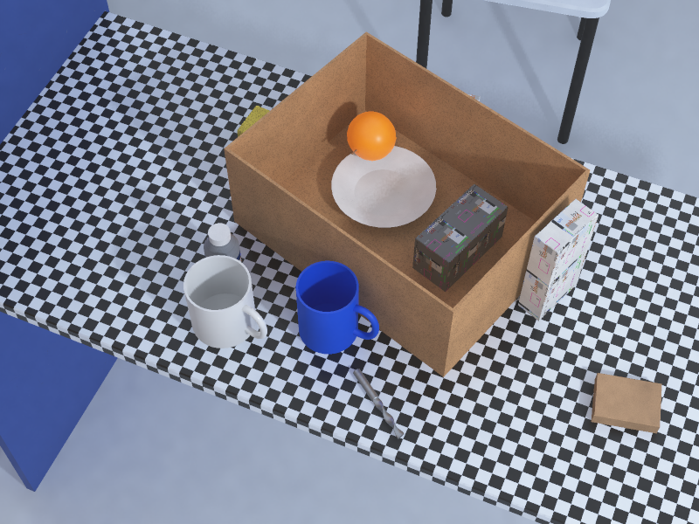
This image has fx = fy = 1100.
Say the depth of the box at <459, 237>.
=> About 1.54 meters.
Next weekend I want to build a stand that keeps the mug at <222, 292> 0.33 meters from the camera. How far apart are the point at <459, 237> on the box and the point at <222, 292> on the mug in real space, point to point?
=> I get 0.35 meters.
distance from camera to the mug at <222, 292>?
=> 1.58 meters or so.
